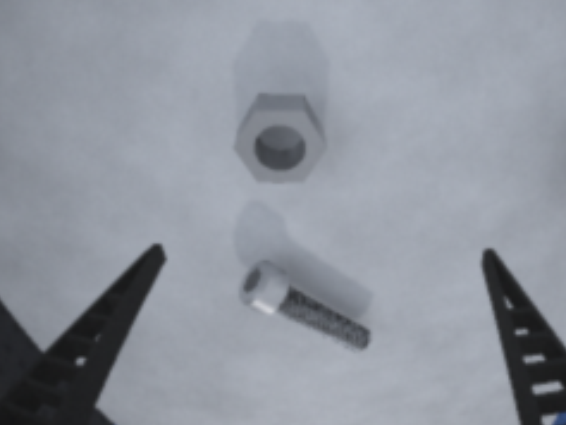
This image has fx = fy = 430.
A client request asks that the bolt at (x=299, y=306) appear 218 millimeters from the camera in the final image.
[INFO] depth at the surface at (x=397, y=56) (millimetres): 191
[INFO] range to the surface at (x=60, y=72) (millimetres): 200
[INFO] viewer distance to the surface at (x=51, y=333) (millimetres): 335
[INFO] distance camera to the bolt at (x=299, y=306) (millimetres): 266
